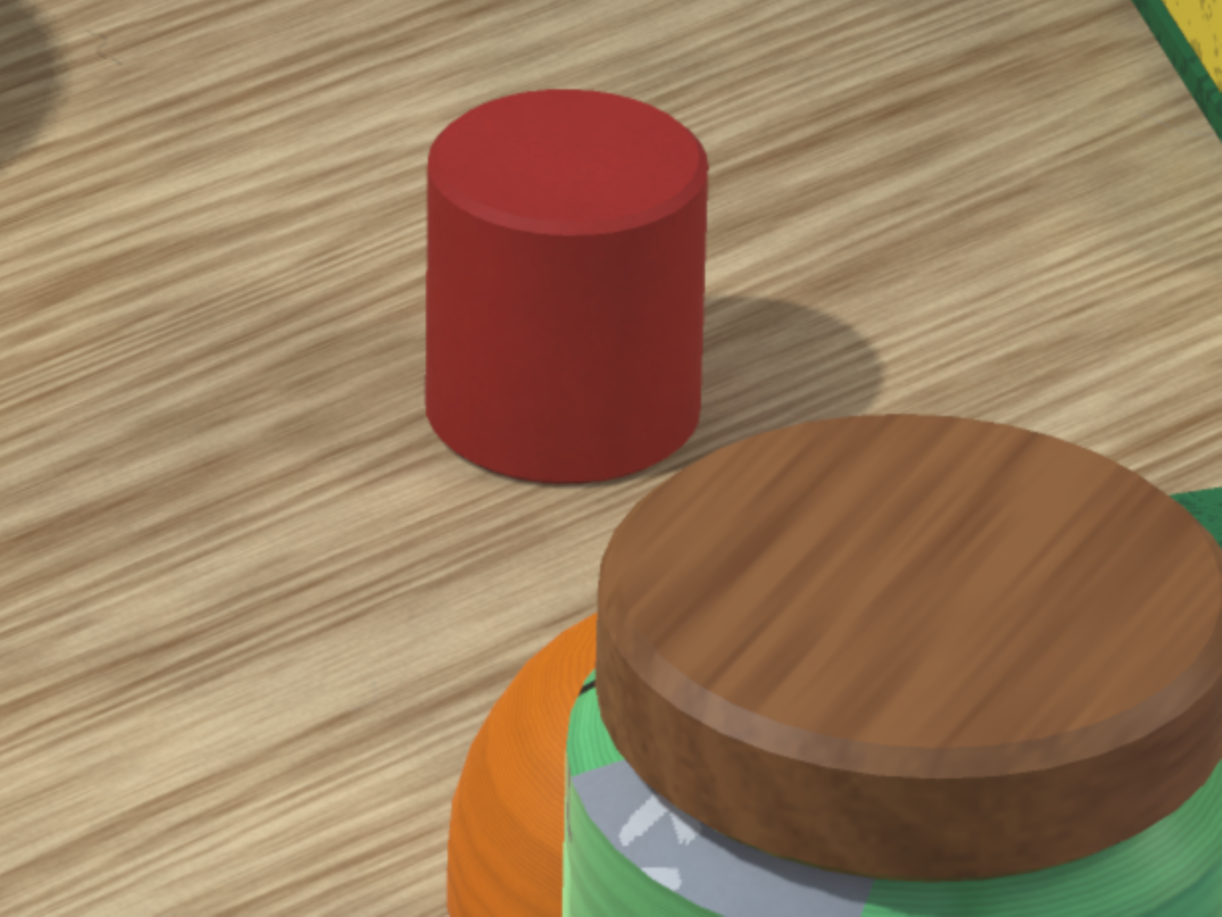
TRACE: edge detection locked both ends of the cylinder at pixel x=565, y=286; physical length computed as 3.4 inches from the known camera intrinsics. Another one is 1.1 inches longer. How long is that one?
That comes to 4.5 inches.
